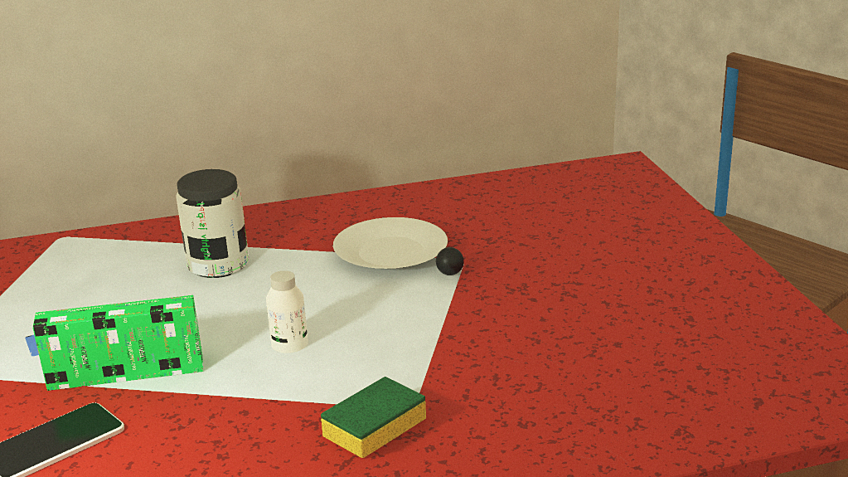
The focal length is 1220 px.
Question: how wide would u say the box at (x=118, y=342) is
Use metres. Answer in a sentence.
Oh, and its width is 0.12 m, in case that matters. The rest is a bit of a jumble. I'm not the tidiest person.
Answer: Width-wise, the box at (x=118, y=342) comes in at 0.12 m.

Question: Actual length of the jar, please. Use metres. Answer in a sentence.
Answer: Along its longest axis, the jar measures 0.19 m.

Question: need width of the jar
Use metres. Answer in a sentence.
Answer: The width across the jar works out to 0.11 m.

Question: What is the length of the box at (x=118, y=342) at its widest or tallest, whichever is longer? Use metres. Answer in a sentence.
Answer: Along its longest axis, the box at (x=118, y=342) measures 0.23 m.

